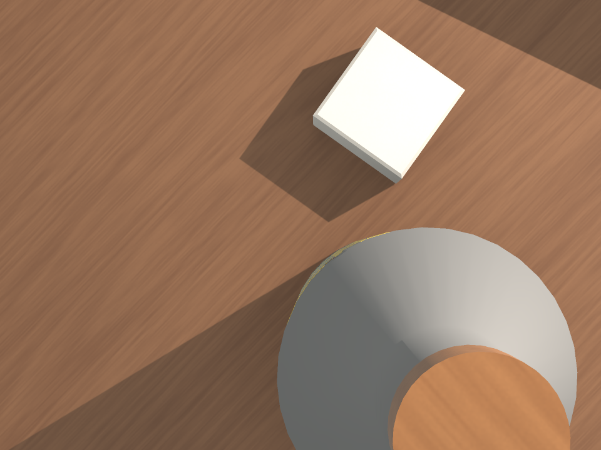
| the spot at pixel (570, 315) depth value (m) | 0.53 |
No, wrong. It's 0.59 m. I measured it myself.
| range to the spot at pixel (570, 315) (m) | 0.59 |
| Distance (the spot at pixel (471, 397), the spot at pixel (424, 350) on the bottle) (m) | 0.04 |
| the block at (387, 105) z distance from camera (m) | 0.55 |
